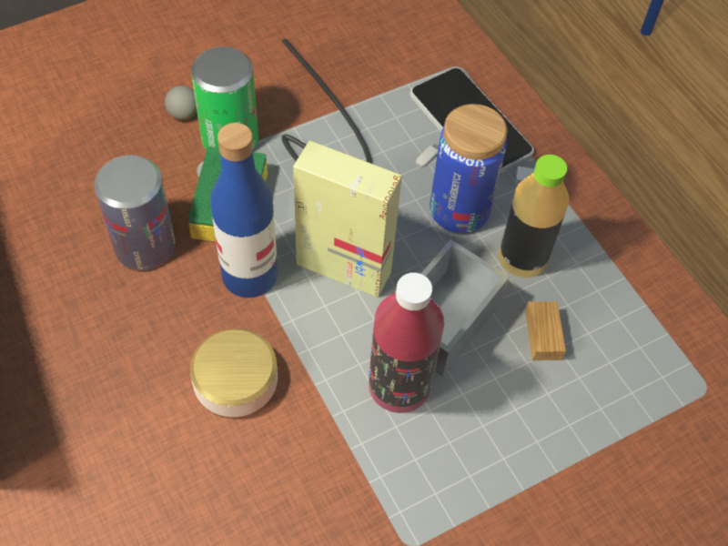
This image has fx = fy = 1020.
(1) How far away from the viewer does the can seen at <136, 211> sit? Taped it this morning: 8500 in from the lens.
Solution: Roughly 39.5 in. The 8500 in figure must have the wrong number or unit.
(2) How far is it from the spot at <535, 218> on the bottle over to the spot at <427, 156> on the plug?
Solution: ~8.3 in
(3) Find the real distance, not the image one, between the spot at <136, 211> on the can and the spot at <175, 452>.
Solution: ~9.4 in
